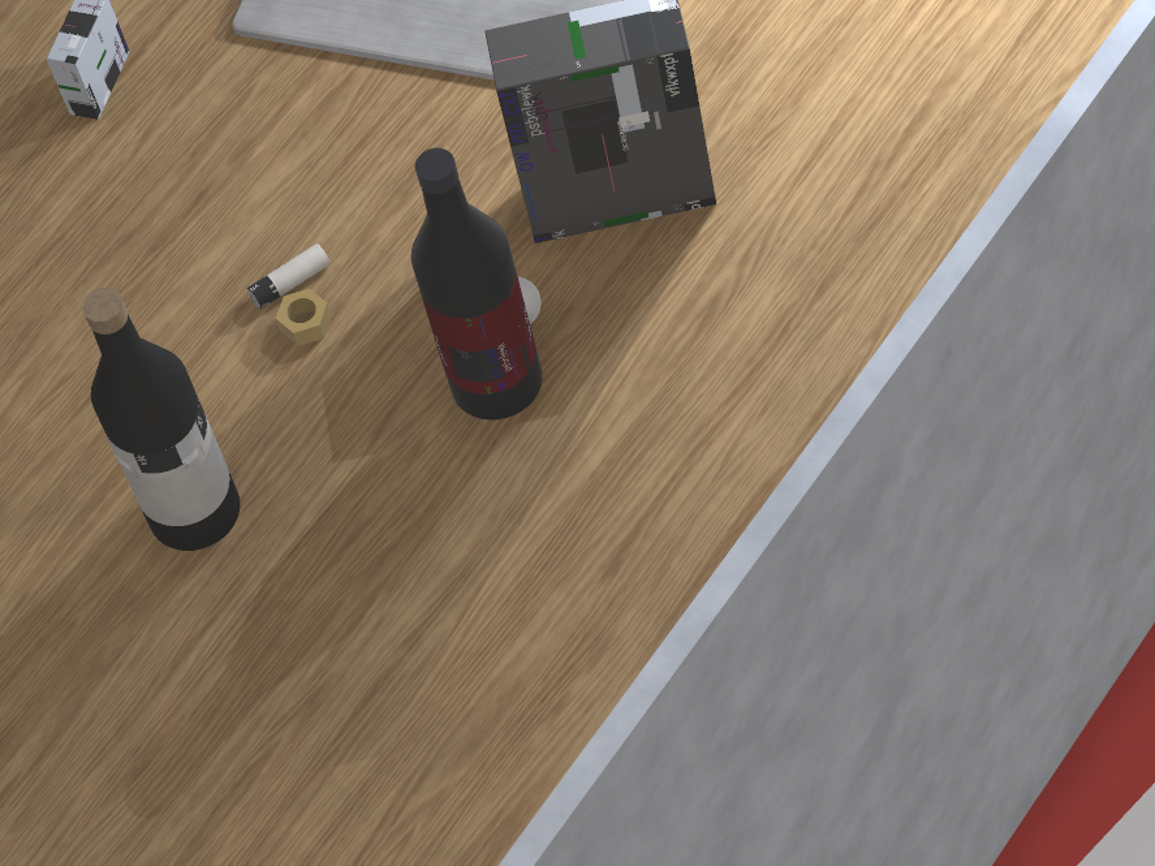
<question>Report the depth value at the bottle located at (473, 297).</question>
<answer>2.7 m</answer>
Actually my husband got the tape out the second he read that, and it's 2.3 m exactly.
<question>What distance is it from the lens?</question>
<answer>2.3 m</answer>
